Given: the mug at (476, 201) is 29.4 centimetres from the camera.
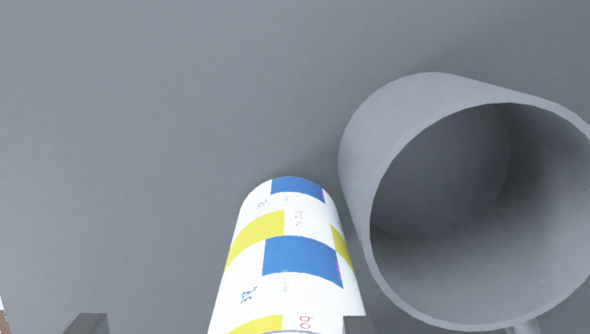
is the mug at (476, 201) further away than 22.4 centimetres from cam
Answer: Yes.
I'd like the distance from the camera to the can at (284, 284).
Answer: Roughly 16.5 centimetres.
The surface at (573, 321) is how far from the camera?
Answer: Roughly 32.7 centimetres.
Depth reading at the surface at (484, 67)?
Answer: Roughly 27.5 centimetres.
